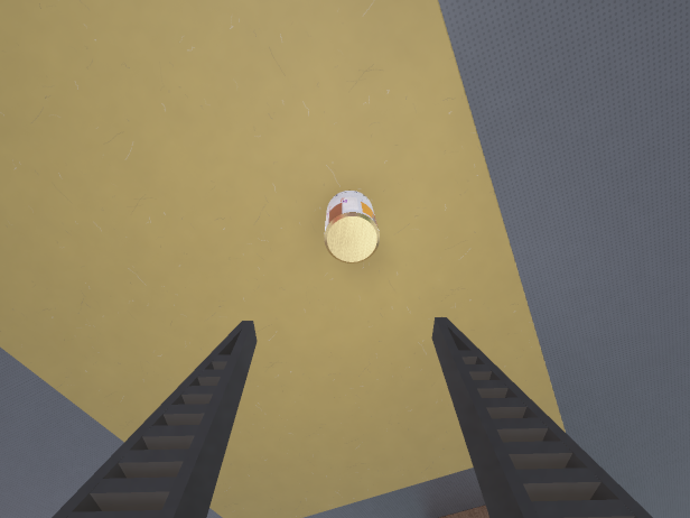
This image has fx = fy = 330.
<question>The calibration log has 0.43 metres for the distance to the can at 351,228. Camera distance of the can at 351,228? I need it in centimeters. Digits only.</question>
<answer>43</answer>
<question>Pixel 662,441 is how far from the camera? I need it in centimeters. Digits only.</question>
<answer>193.6</answer>
